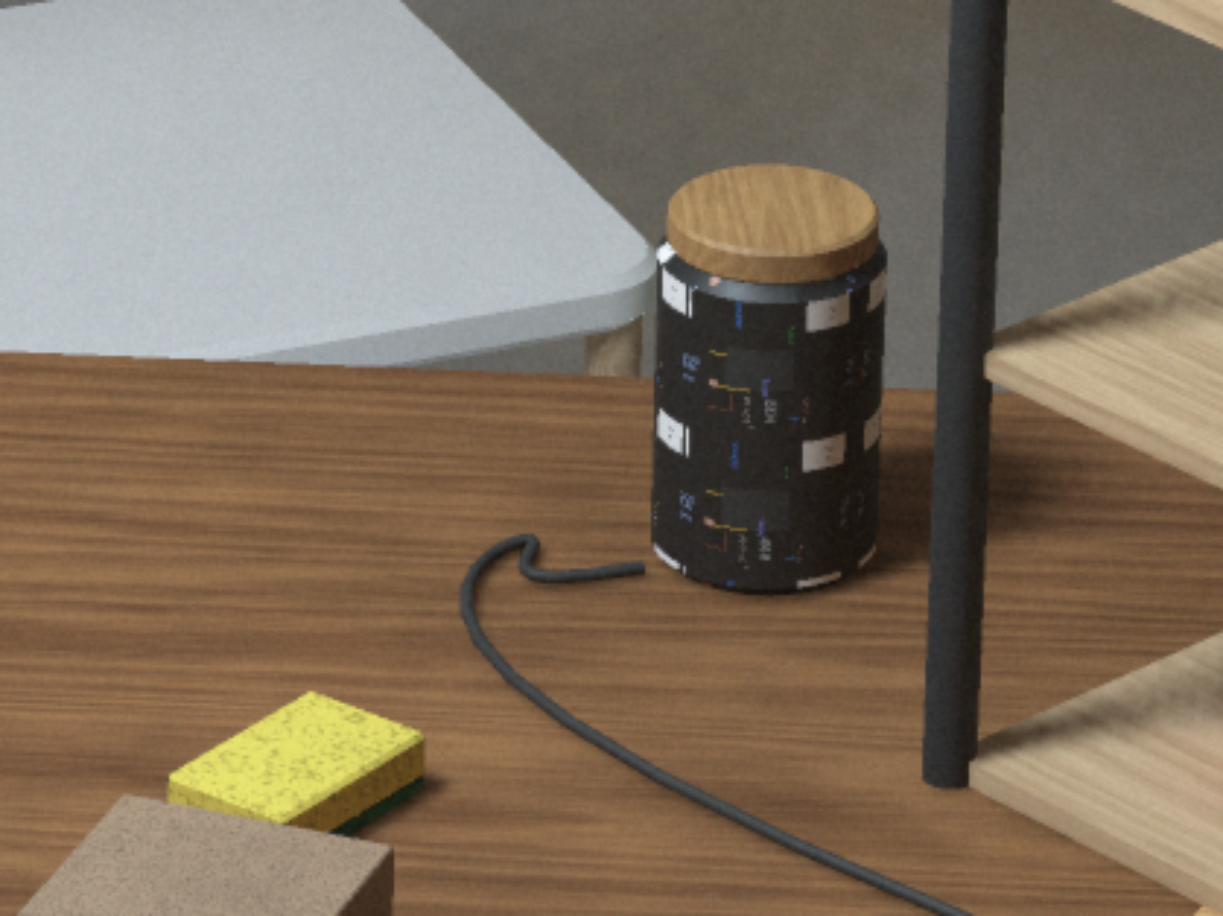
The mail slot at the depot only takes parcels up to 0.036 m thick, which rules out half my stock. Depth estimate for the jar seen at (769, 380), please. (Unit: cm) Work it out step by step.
Physical size ≈ 16.7 cm
Endpoints: (762, 594), (775, 165)
Size in pixels = sqrt((775 - 762)^2 + (594 - 165)^2) = 429 px
Focal length ≈ 9900 px
Depth = focal length * physical size / size in pixels = 9900 * 16.7 / 429 = 385.4 cm
